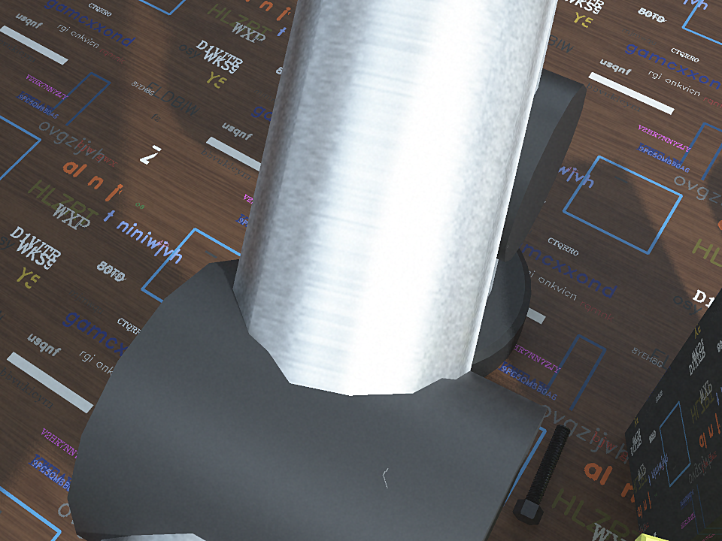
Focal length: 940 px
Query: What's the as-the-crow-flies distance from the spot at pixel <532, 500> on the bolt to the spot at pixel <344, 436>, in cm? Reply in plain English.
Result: The vector from the spot at pixel <532, 500> on the bolt to the spot at pixel <344, 436> has a length of 31 centimeters.
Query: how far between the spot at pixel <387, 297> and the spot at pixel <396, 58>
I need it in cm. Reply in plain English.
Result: A straight line from the spot at pixel <387, 297> to the spot at pixel <396, 58> would be 5 centimeters long.
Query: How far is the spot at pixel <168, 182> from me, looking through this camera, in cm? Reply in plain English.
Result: The spot at pixel <168, 182> is at a depth of 59 centimeters.
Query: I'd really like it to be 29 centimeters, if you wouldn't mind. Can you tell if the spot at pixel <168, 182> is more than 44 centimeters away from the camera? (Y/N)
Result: Y
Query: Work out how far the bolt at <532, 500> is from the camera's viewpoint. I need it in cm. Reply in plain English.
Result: The camera is separated from the bolt at <532, 500> by 48 centimeters.
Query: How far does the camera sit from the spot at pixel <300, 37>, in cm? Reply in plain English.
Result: The spot at pixel <300, 37> is at a depth of 22 centimeters.
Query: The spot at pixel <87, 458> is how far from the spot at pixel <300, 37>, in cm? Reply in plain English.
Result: Measured in 3D, the distance from the spot at pixel <300, 37> to the spot at pixel <87, 458> is 11 centimeters.
